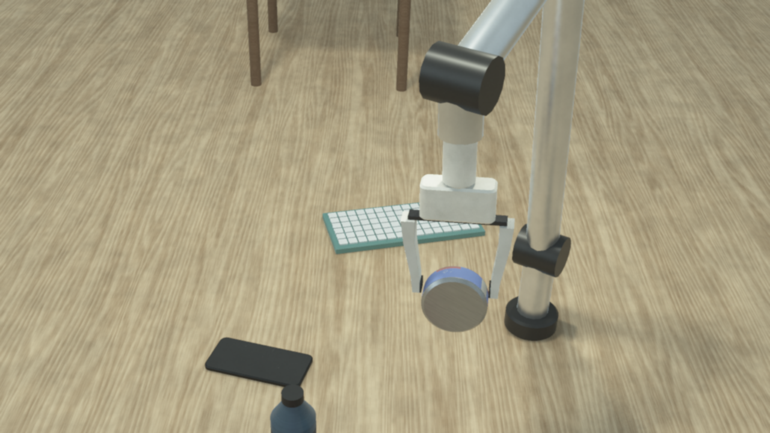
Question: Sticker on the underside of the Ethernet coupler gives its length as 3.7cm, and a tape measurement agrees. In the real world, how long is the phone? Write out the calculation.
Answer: Depth ~ 141.6 cm
Edges: (212, 352), (306, 372)
Apparent size = sqrt((306 - 212)**2 + (372 - 352)**2) = 96 px
Focal length ~ 890 px
Real size = depth * apparent size / focal length = 141.6 * 96 / 890 = 15.3 cm
